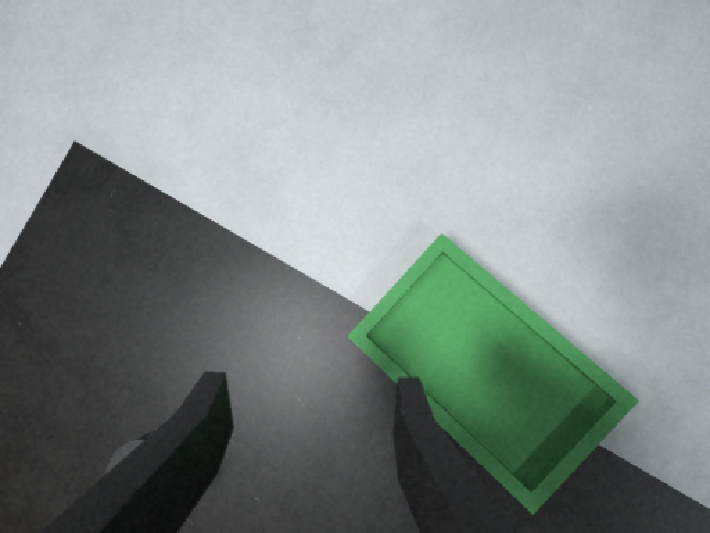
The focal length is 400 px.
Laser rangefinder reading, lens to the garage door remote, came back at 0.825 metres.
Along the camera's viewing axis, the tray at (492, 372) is 0.219 metres out.
